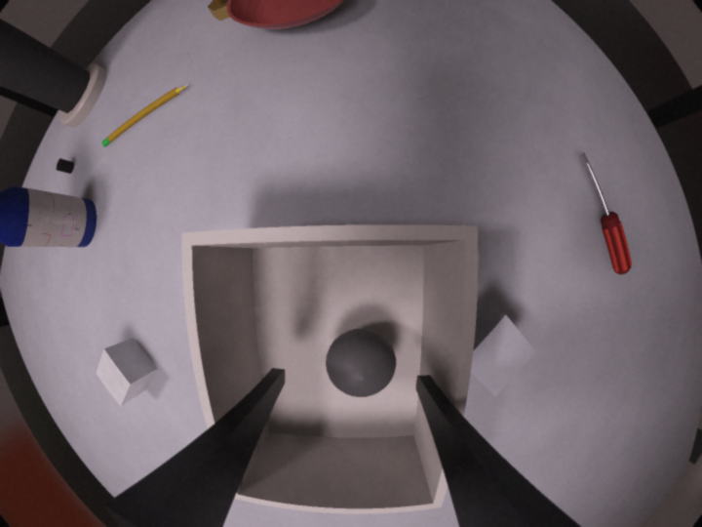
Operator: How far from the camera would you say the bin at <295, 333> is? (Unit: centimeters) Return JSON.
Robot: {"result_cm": 17.8}
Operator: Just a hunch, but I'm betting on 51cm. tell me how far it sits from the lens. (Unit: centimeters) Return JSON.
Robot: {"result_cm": 17.8}
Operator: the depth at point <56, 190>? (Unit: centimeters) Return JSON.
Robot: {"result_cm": 18.7}
